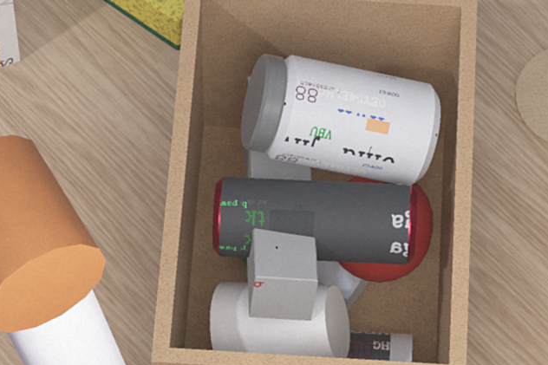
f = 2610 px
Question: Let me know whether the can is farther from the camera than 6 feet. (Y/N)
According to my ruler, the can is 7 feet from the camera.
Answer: Y.

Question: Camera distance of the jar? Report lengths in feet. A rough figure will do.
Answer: 7 feet.

